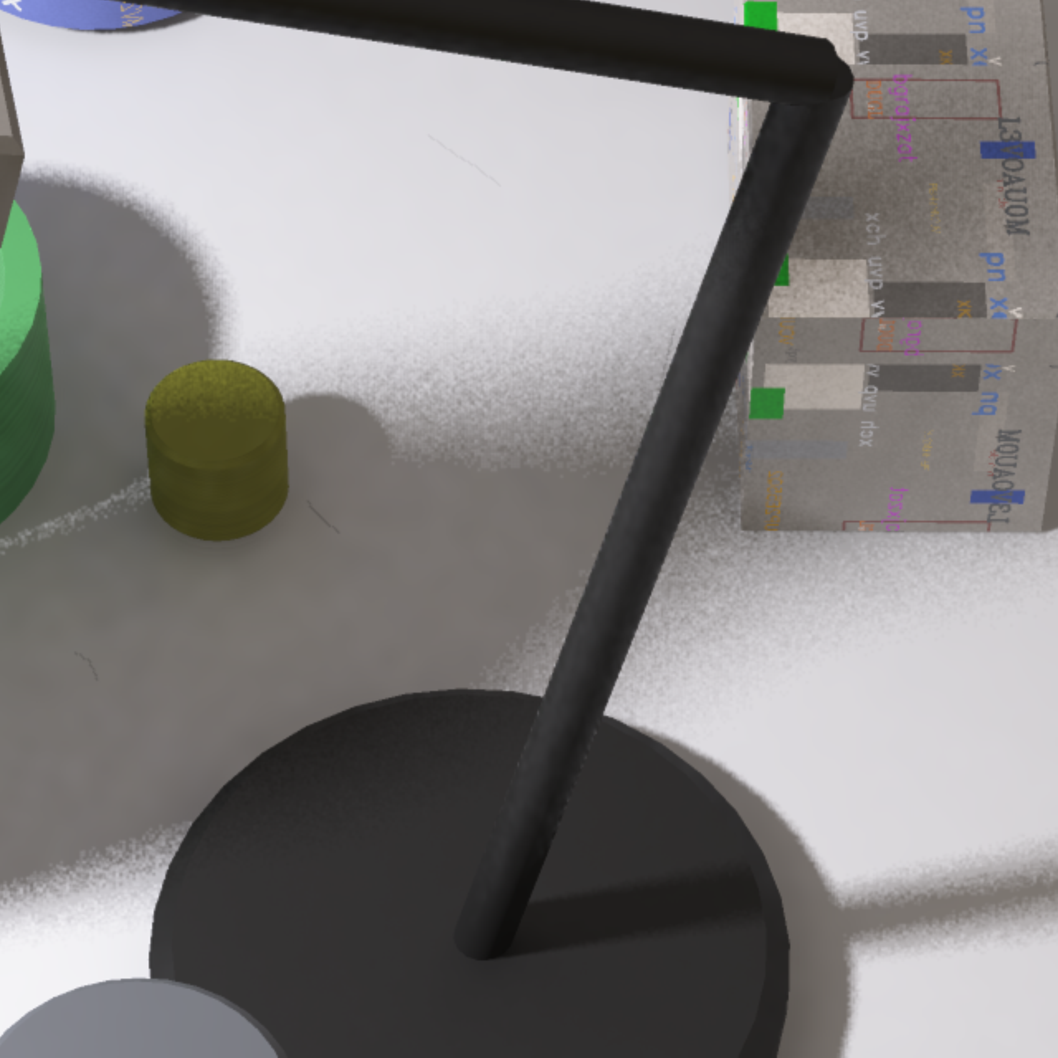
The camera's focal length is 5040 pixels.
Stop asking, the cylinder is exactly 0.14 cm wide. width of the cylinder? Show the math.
0.14 cm can't be right, so I'll go by the picture.
Depth ≈ 109.9 cm
Edges: (147, 453), (286, 446)
Span in the image = √((286 - 147)² + (453 - 446)²) = 139 px
Real span = depth × span in the image / focal length = 109.9 × 139 / 5040 = 3.0 cm
